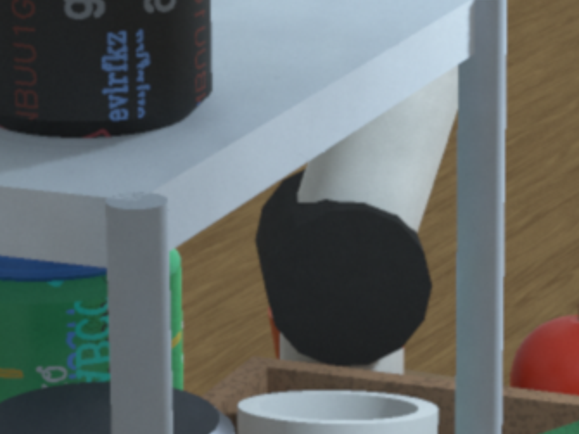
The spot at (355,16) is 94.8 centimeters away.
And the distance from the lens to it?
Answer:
94.8 centimeters.
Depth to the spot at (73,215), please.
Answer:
The depth is 76.6 centimeters.
